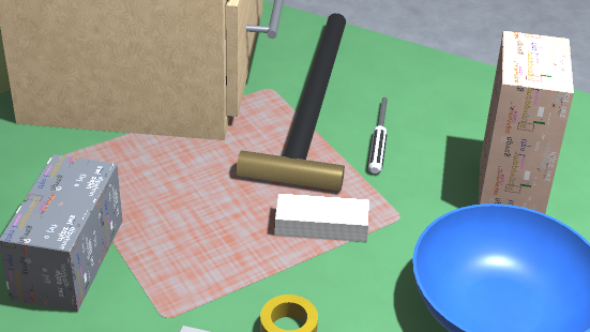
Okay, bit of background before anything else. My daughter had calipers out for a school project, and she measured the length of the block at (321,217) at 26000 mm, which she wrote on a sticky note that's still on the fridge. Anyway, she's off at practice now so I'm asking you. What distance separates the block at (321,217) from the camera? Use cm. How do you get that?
26000 mm can't be right, so I'll go by the picture.
True size: about 9.0 cm
Edge pixels: (275, 214), (367, 220)
Size in the image = sqrt((367 - 275)^2 + (220 - 214)^2) = 92 px
Focal length: about 970 px
Depth = focal length * true size / size in the image = 970 * 9.0 / 92 = 94.9 cm
